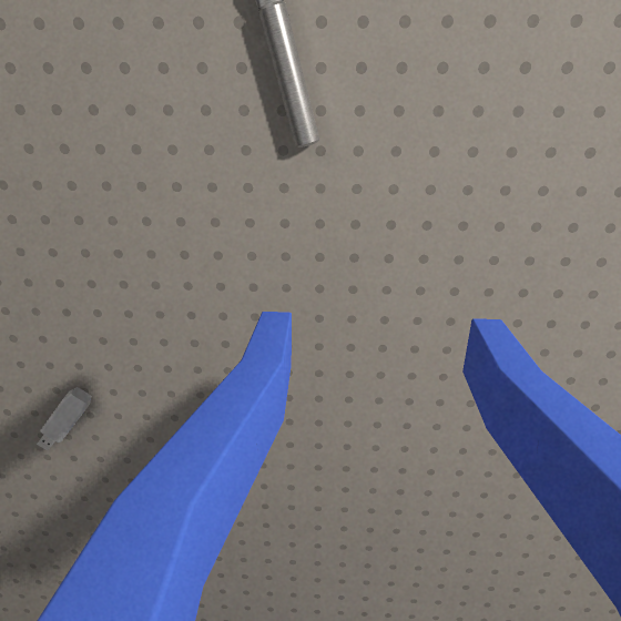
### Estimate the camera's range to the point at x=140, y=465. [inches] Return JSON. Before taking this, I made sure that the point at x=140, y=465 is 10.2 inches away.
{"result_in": 10.2}

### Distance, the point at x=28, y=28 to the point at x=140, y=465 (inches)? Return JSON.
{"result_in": 7.6}

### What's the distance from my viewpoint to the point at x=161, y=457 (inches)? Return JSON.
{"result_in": 3}

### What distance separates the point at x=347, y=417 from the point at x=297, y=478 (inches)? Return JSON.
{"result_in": 1.8}

